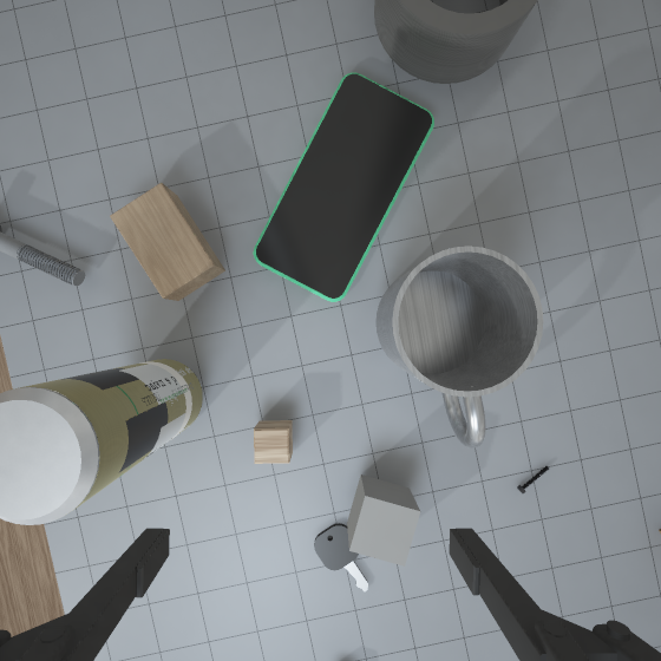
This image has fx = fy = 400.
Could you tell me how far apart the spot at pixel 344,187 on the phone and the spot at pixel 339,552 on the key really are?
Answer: 25.3 centimetres
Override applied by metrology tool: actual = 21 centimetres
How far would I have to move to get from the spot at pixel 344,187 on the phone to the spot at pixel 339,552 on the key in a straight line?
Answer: 21 centimetres
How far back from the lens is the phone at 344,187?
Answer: 22.7 centimetres
